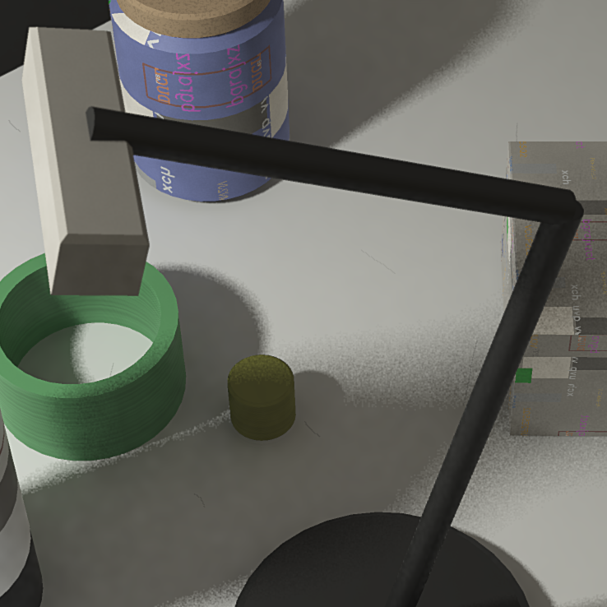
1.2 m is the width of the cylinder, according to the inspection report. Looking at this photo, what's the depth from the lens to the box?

Approx. 33.4 inches.

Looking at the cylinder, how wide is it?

1.2 m can't be right. It looks like about 1.2 inches.

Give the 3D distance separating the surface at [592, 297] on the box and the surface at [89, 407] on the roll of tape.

Approx. 9.1 inches.

